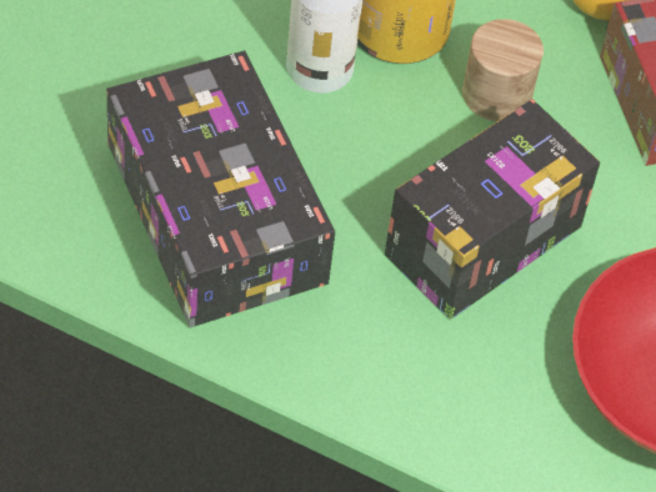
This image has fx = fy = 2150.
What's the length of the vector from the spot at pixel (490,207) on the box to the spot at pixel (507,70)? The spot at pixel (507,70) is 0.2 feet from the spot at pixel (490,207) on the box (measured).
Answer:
0.2 feet
